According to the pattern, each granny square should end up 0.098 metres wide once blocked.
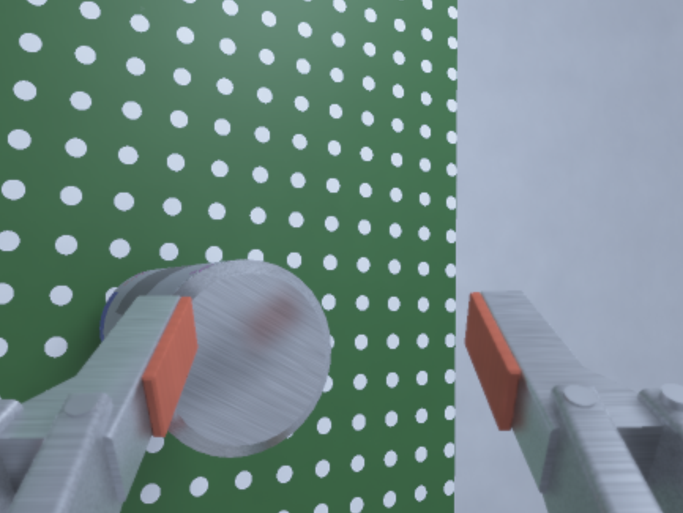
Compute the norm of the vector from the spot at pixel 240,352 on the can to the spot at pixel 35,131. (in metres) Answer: 0.169 metres
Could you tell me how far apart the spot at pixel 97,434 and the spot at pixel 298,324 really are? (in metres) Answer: 0.077 metres
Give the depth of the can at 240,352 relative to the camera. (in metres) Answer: 0.141 metres
